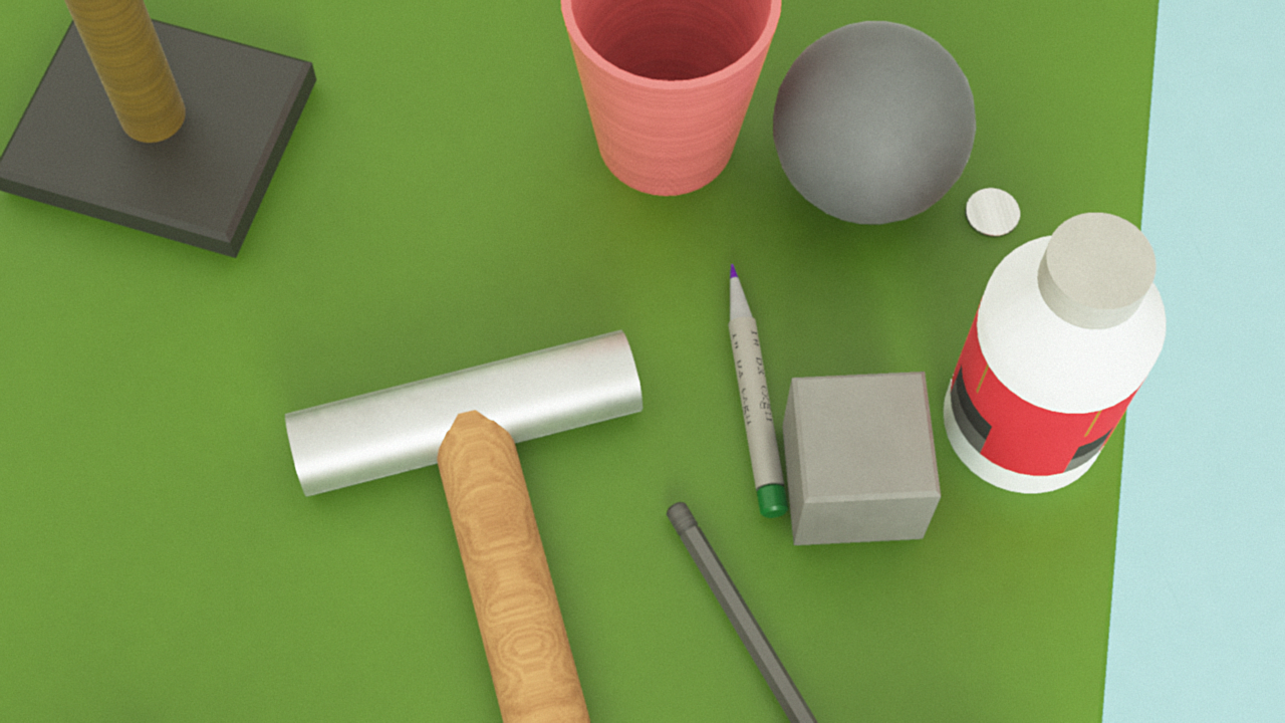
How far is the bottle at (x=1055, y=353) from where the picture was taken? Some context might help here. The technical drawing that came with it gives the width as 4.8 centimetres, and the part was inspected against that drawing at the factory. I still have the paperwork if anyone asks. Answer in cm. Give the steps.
Real span ≈ 4.8 cm, as given
Endpoints: (978, 305), (1133, 395)
Span in the image = √((1133 − 978)² + (395 − 305)²) = 179 px
Focal length ≈ 1890 px
Distance from the camera = focal length × real span ÷ span in the image = 1890 × 4.8 ÷ 179 = 50.7 cm
